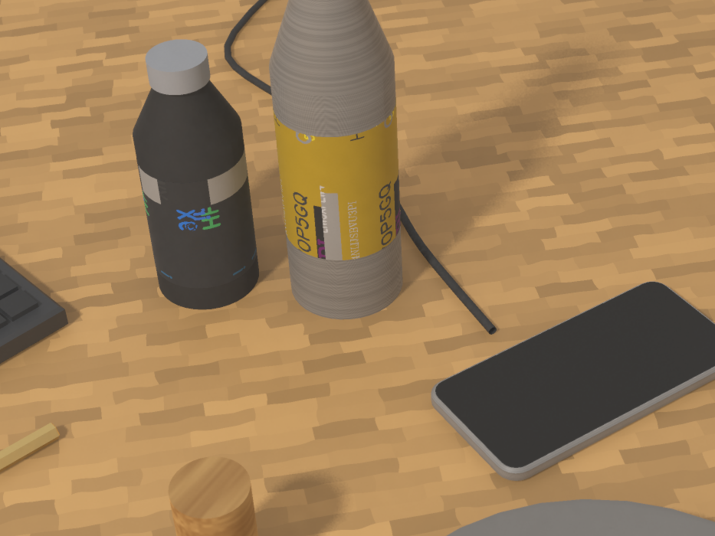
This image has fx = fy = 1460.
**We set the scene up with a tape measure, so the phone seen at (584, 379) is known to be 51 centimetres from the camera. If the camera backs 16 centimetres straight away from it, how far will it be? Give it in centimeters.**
67

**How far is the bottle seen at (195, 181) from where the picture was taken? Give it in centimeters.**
51.9

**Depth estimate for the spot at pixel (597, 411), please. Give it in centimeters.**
49.8

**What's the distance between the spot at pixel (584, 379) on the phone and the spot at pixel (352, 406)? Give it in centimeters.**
8.2

